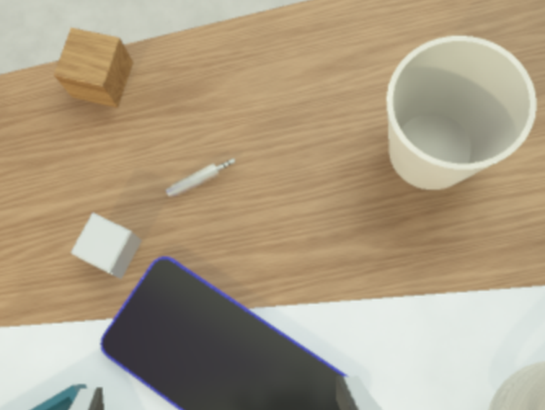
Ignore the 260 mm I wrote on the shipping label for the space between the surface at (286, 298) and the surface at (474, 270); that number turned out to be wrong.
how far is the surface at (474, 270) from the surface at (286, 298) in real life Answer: Around 120 mm.
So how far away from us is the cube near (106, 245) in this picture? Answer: Depth: 395 mm.
